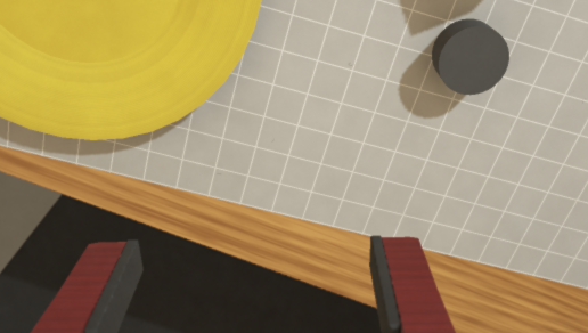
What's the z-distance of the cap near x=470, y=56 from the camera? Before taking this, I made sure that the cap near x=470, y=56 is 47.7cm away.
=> 47.7cm
